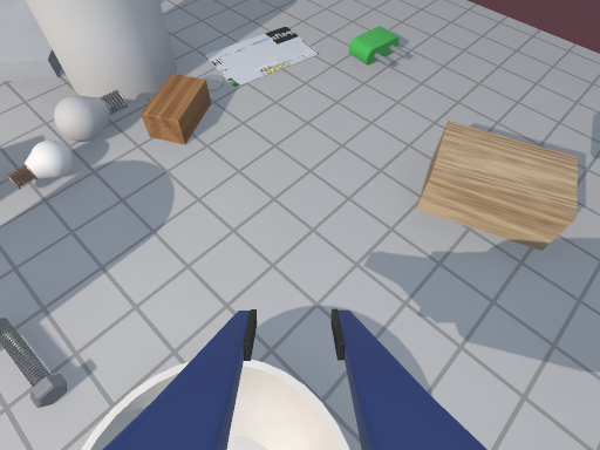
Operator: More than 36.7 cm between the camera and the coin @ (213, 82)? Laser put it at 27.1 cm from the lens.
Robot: no
